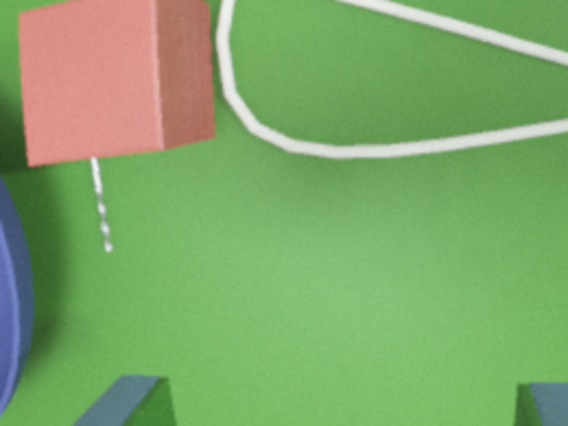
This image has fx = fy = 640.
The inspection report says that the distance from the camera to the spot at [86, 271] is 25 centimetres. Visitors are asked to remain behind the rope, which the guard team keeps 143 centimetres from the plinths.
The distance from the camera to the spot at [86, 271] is 25 centimetres.
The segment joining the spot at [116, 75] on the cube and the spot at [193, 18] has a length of 4 centimetres.
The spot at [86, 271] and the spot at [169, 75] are 10 centimetres apart.
